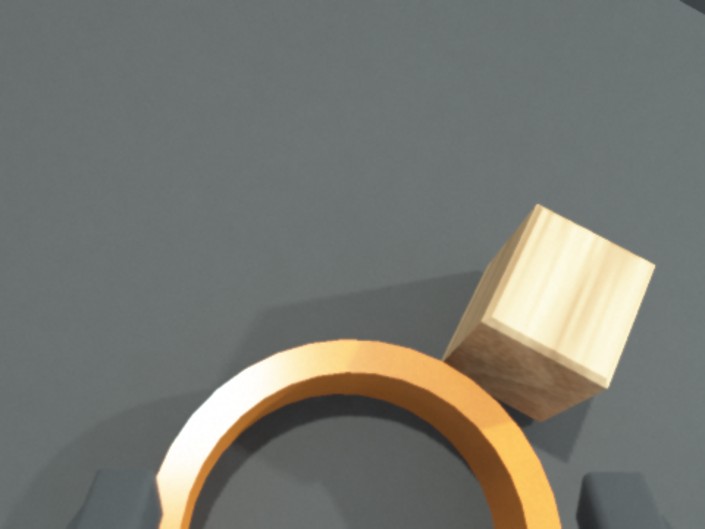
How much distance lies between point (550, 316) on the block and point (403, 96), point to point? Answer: Estimated: 9.6cm.
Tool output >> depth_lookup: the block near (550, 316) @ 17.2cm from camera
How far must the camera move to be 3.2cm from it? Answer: Going by the figure you gave, it's 14cm.
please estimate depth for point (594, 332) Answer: It's 17.2cm away.
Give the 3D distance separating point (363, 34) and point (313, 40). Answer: Straight line: 1.6cm.
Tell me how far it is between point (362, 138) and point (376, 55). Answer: Straight line: 3cm.
